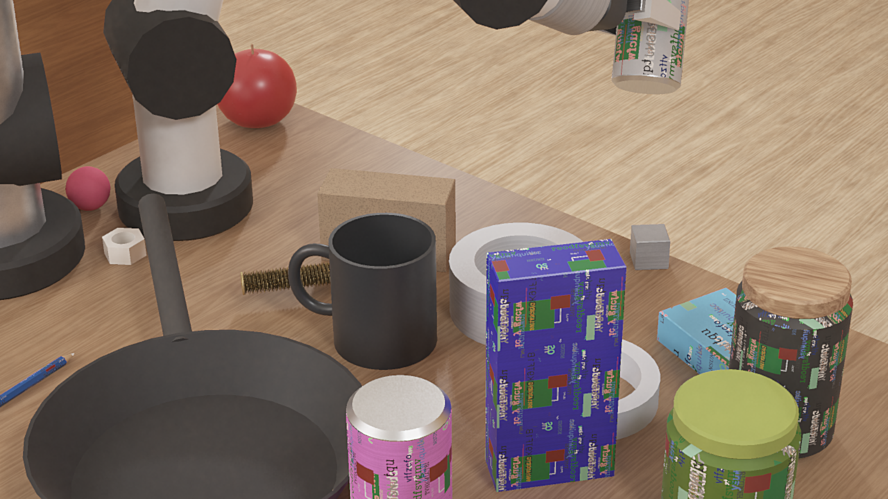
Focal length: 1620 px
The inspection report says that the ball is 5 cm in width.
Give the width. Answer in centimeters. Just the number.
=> 5
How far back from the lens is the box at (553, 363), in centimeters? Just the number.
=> 140.4
